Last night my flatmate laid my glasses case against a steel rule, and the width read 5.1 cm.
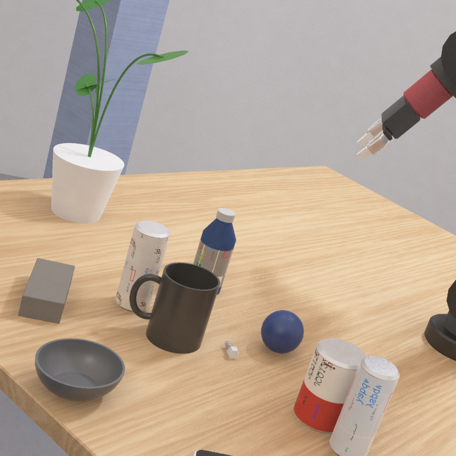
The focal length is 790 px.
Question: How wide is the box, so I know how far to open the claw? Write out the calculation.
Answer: Distance from the camera ≈ 110.3 cm
Edge pixels: (26, 285), (67, 295)
Apparent size = √((67 − 26)² + (295 − 285)²) = 42 px
Real size = distance from the camera × apparent size / focal length = 110.3 × 42 / 790 = 5.9 cm
